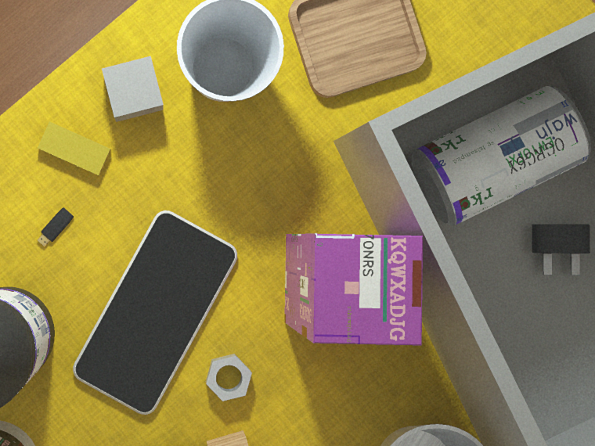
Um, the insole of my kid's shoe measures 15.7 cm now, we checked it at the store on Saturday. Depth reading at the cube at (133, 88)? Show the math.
Actual span ≈ 3.8 cm
Opposite edges: (109, 95), (157, 82)
Span in the image = sqrt((157 - 109)^2 + (95 - 82)^2) = 50 px
Focal length ≈ 1230 px
Distance from the camera = focal length * actual span / span in the image = 1230 * 3.8 / 50 = 93.5 cm
